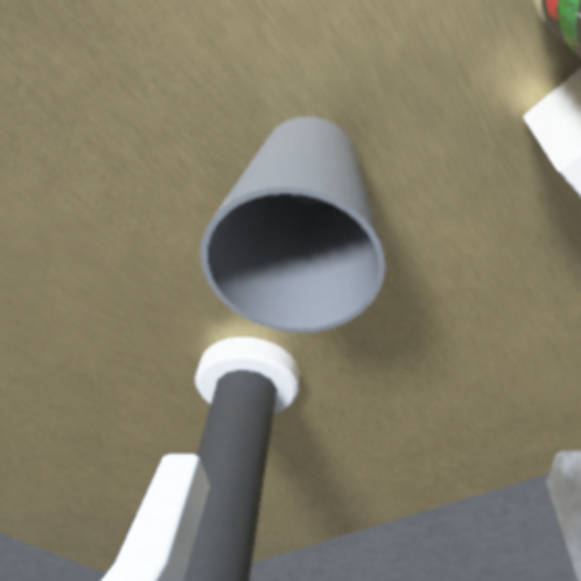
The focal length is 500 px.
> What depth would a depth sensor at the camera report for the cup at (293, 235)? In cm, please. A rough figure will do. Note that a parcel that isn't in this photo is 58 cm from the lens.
32 cm.
